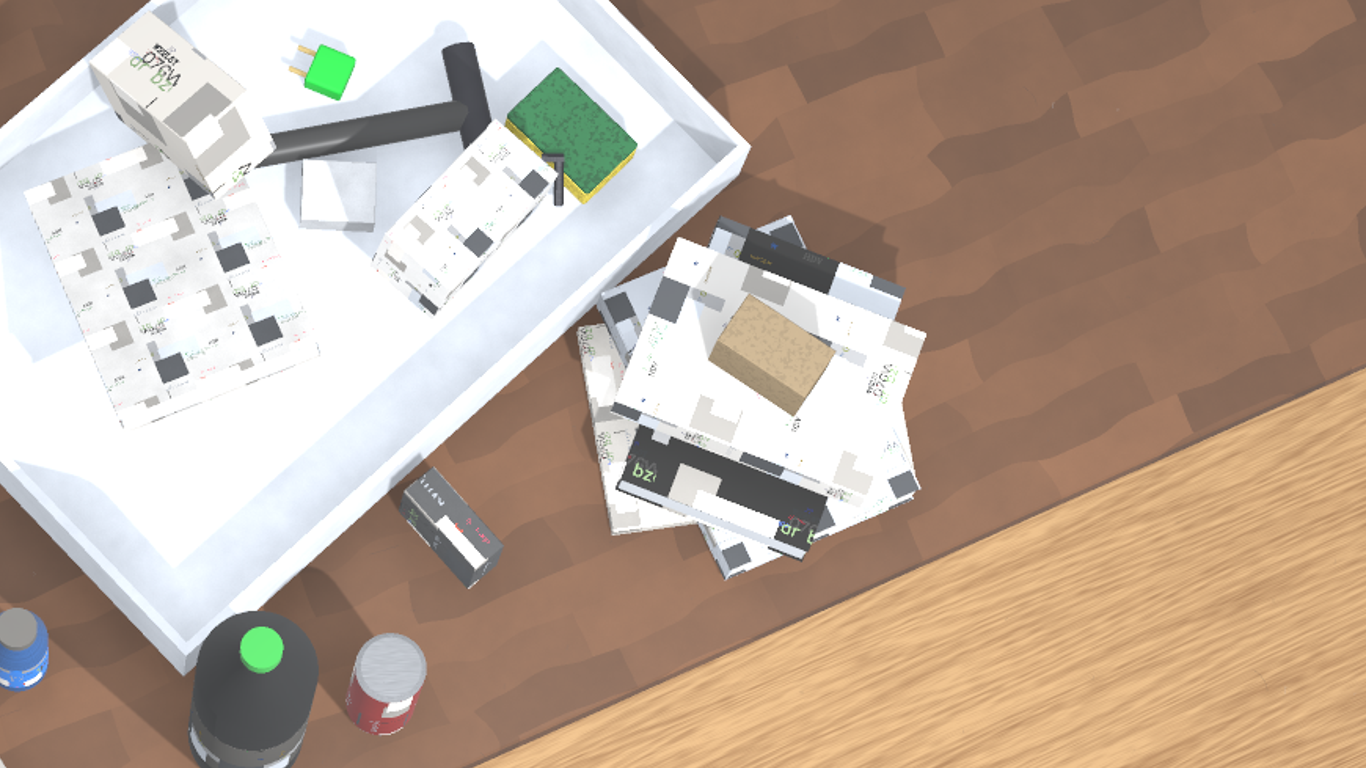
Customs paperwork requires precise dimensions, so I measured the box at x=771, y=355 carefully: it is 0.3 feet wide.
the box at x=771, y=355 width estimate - 0.3 feet
